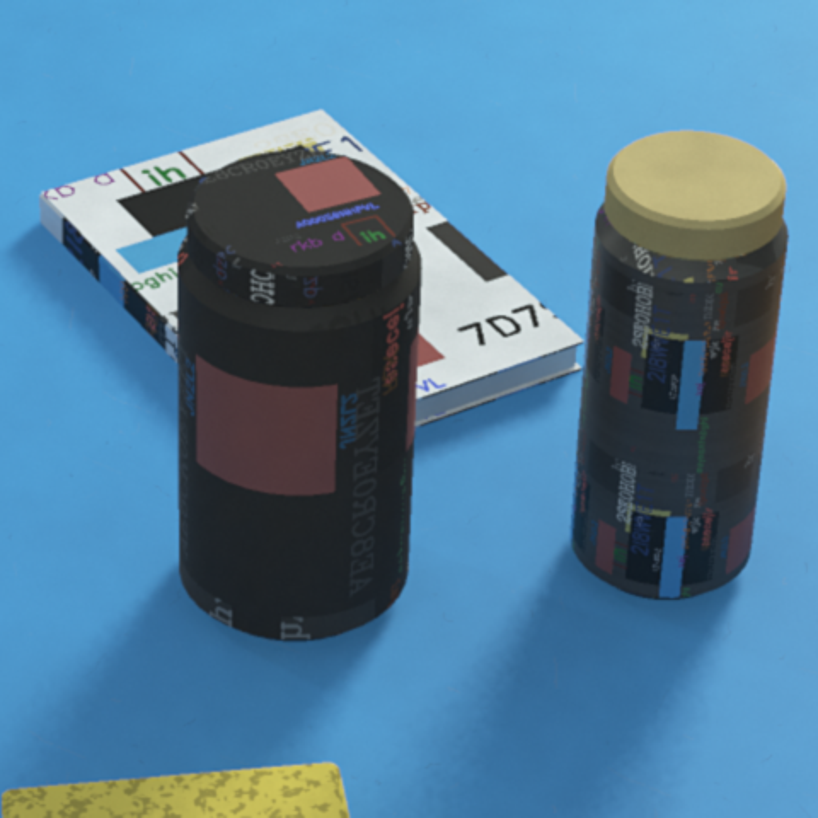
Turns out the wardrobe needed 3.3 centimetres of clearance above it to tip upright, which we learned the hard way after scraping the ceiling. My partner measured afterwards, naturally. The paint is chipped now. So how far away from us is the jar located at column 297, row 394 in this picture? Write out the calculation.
True size: about 15.8 cm
Opposite edges: (299, 150), (299, 639)
Size in the image = 639 - 150 = 489 px
Focal length: about 3440 px
Depth = focal length * true size / size in the image = 3440 * 15.8 / 489 = 111.1 cm
